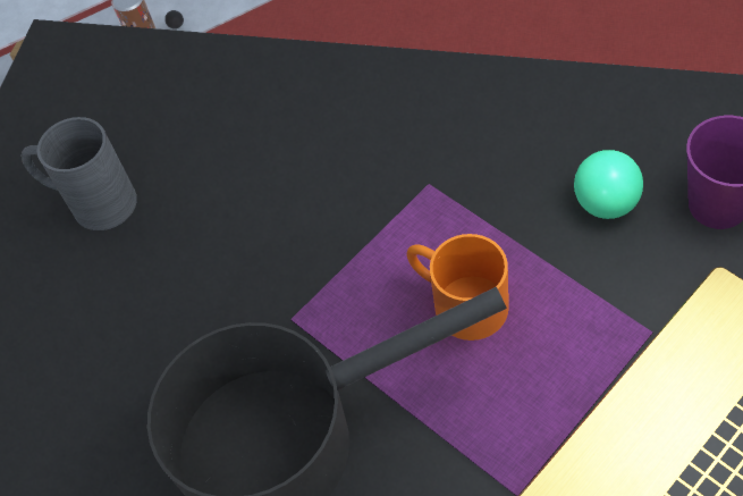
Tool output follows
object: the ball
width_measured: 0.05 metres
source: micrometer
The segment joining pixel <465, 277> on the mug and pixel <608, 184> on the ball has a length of 0.126 metres.
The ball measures 0.05 metres across.
